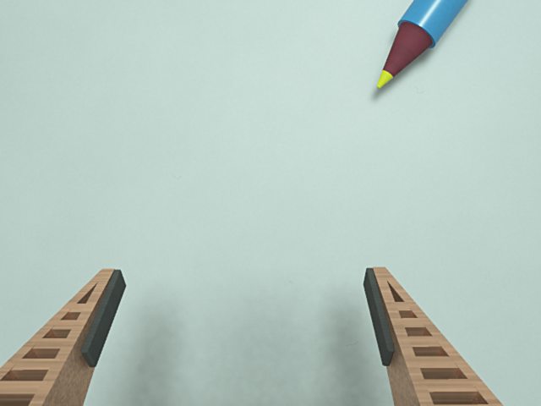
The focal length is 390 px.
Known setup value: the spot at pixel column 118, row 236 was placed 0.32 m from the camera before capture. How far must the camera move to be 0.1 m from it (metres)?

0.22 m

